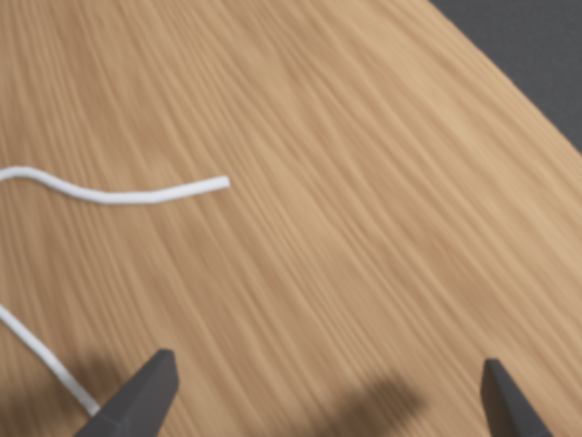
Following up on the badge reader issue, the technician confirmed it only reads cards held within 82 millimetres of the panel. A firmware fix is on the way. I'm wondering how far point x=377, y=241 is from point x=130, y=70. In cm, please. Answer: approx. 12.7 cm
